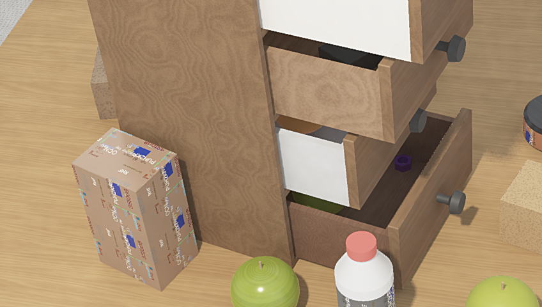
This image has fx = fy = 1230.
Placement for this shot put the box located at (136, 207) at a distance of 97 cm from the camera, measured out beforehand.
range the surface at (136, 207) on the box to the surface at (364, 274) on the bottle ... 19 cm.
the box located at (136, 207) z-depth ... 97 cm.
